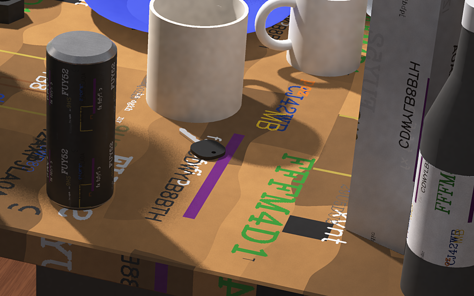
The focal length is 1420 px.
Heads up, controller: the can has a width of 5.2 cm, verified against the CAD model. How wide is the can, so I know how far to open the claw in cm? 5.2 cm.
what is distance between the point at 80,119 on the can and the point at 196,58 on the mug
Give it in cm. 18 cm.
